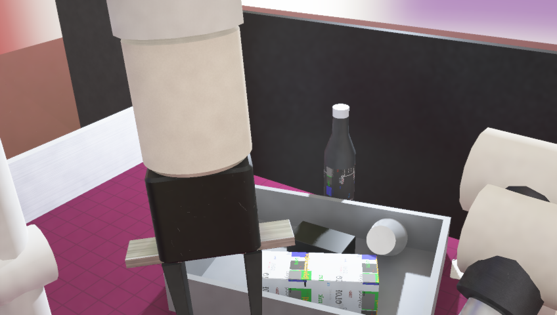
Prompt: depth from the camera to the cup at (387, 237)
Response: Its depth is about 93.1 cm.

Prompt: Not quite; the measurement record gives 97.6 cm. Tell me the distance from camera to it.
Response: The depth is 97.6 cm.

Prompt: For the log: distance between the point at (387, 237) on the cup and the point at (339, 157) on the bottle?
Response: 21.4 cm

